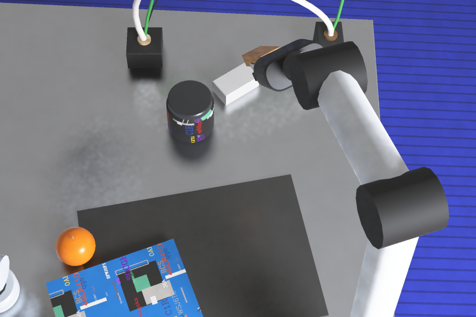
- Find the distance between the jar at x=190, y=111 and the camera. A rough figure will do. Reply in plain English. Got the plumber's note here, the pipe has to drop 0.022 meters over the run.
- The depth is 1.5 meters.
